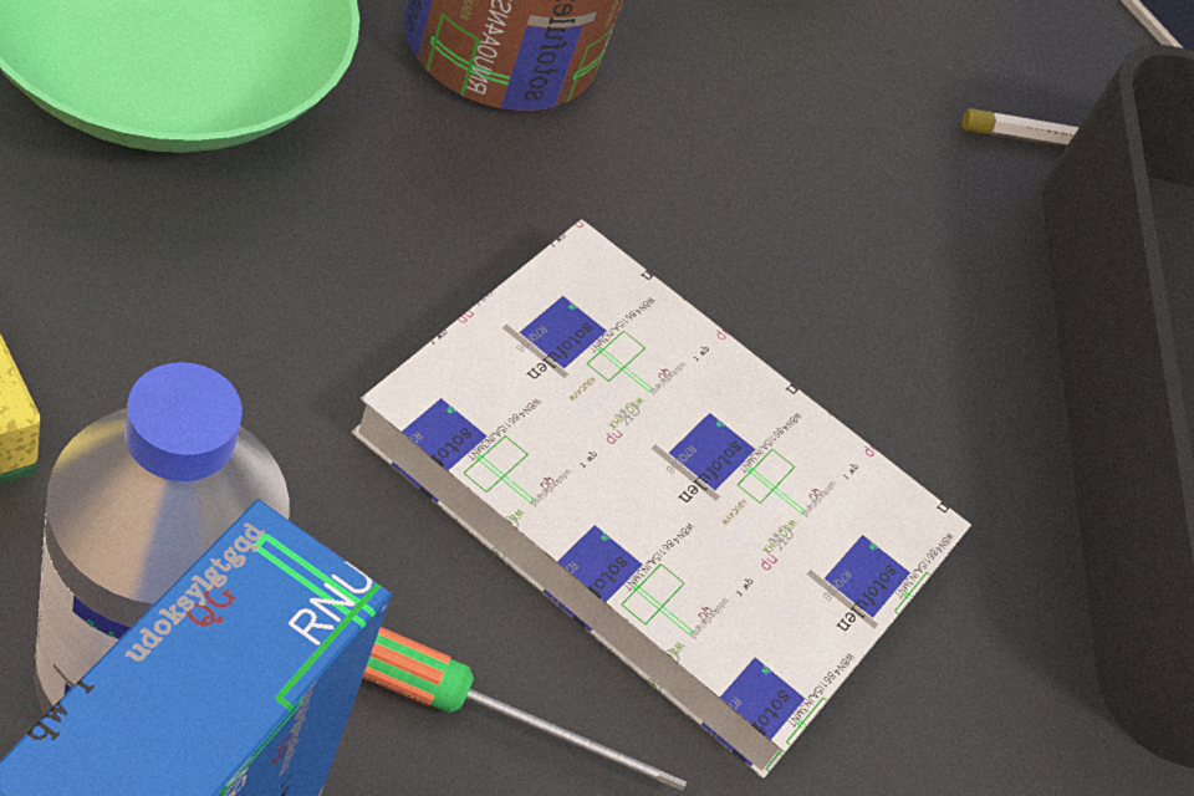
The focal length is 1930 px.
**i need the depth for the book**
70.6 cm

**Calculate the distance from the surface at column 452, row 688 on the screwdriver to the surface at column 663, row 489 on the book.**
11.5 cm

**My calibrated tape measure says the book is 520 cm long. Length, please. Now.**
I think there's been a mix-up: it looks like 19.5 cm, not 520 cm.

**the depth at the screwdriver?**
64.3 cm

